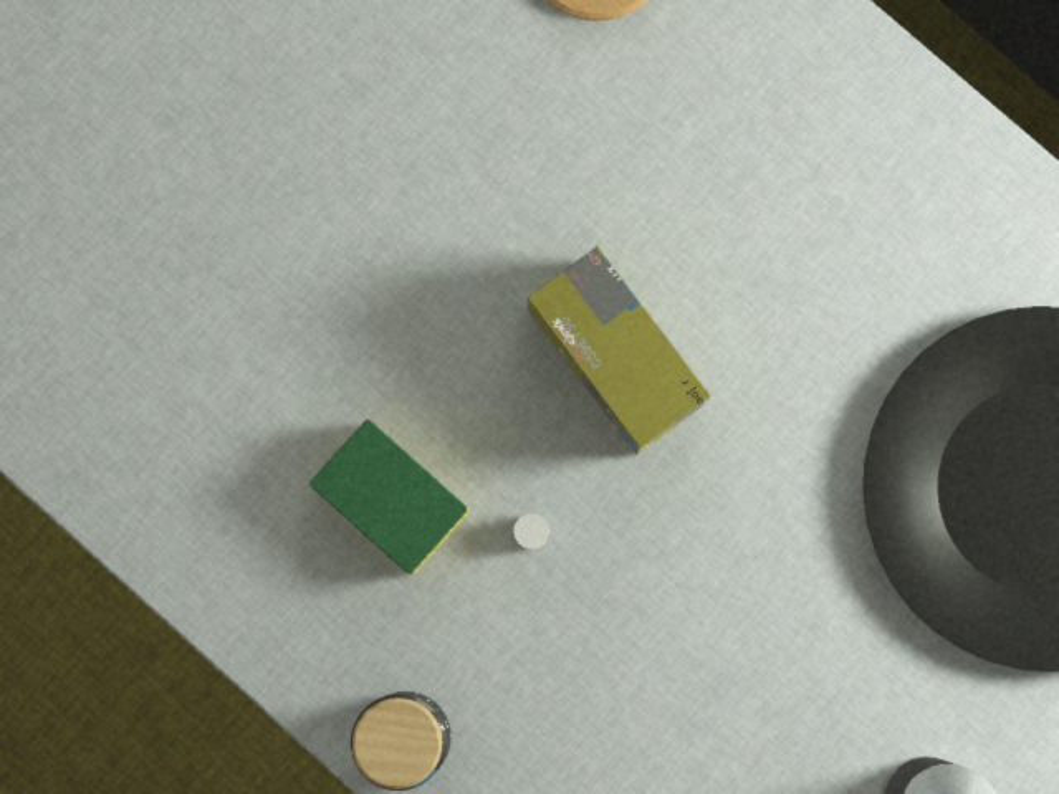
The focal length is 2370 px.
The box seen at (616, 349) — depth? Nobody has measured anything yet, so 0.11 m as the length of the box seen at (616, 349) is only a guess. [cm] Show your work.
Real span ≈ 13.4 cm
Edge pixels: (559, 273), (673, 425)
Apparent span = √((673 − 559)² + (425 − 273)²) = 190 px
Depth = focal length × real span / apparent span = 2370 × 13.4 / 190 = 167.1 cm
